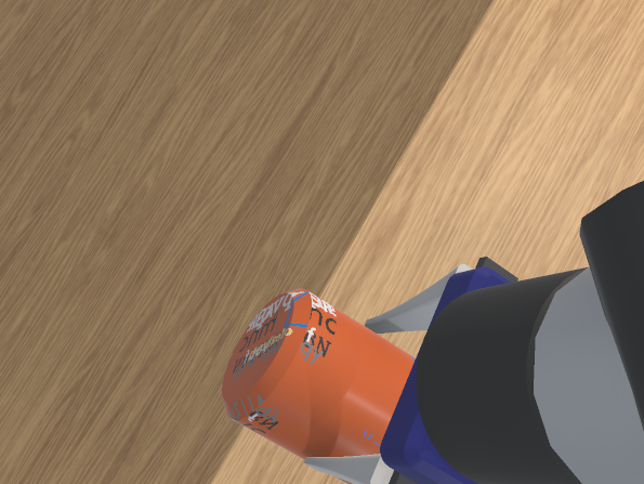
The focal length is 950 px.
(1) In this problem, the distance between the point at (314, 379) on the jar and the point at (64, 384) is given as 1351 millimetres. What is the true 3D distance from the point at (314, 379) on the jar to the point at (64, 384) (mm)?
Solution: 1351 millimetres
